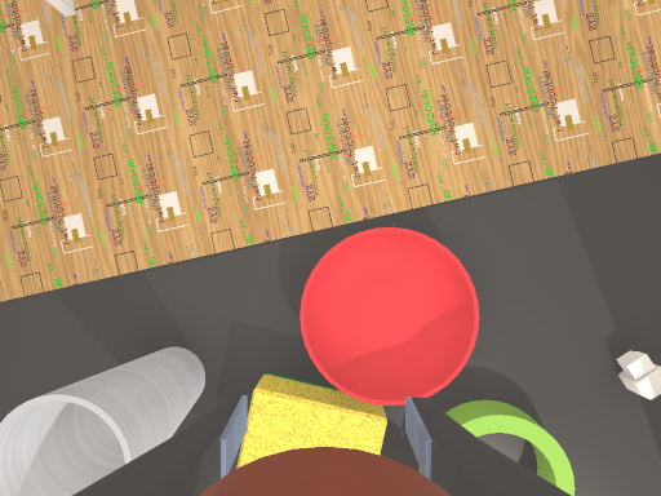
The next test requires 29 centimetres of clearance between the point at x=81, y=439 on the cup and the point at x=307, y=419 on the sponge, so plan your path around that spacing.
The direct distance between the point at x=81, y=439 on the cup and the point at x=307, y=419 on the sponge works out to 13.3 centimetres.
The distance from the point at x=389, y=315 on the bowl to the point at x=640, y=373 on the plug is 17.8 centimetres.
